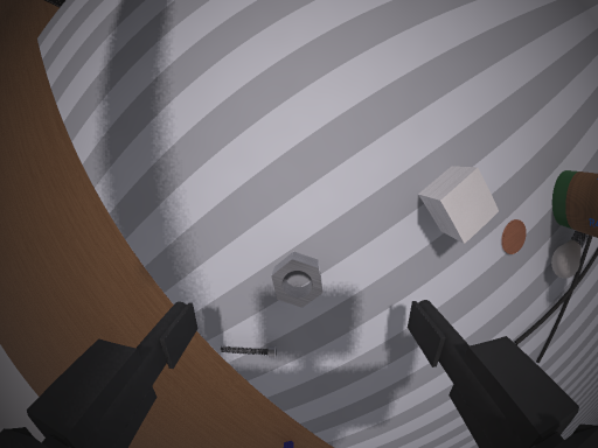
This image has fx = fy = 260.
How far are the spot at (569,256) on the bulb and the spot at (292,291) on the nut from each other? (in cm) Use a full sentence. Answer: Measured in 3D, the distance from the spot at (569,256) on the bulb to the spot at (292,291) on the nut is 20.9 centimetres.
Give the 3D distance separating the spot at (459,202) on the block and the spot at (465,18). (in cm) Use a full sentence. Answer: A straight line from the spot at (459,202) on the block to the spot at (465,18) would be 13.1 centimetres long.
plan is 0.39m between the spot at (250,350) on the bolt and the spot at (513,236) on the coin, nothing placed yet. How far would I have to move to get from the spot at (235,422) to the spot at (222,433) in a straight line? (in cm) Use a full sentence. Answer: As the crow flies, the spot at (235,422) to the spot at (222,433) is 21.6 centimetres.
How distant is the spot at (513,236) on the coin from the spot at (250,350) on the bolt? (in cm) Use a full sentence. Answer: Measured in 3D, the distance from the spot at (250,350) on the bolt to the spot at (513,236) on the coin is 19.7 centimetres.
